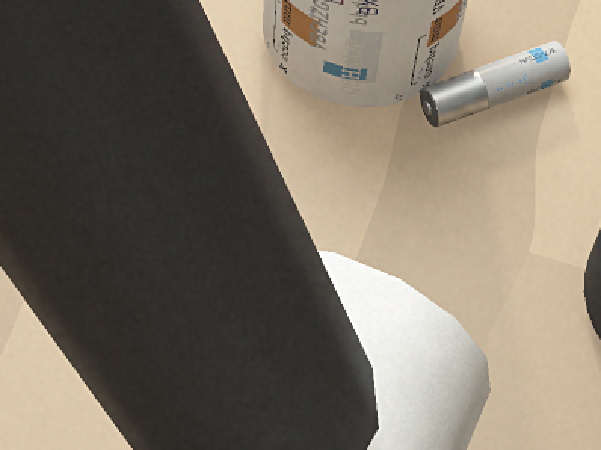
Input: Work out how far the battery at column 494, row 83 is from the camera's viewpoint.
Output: About 69.3 centimetres.
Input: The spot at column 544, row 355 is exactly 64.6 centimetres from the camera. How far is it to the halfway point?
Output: 32.3 centimetres.
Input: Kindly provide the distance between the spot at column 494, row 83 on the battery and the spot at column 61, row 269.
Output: About 37.2 centimetres.
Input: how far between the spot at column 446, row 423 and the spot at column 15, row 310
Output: About 23.8 centimetres.
